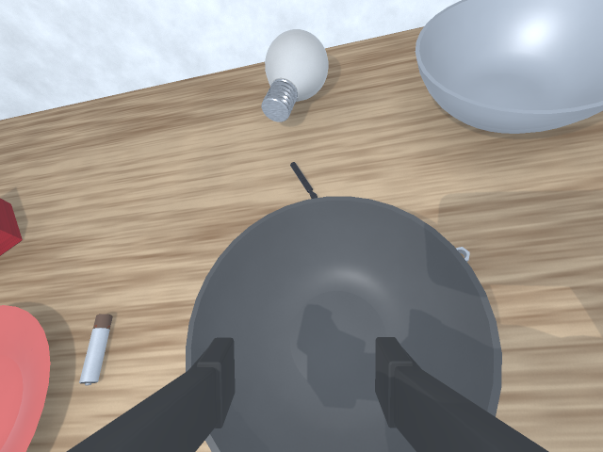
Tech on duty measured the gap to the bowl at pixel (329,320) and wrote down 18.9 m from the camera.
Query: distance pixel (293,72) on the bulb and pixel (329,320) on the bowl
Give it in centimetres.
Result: Approximately 20.4 cm.
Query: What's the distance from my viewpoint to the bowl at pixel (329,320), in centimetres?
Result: Roughly 18.9 cm. The 18.9 m figure must have the wrong number or unit.
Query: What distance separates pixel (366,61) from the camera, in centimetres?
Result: Maybe 31.4 cm.
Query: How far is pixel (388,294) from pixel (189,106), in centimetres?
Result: Estimated: 29.2 cm.
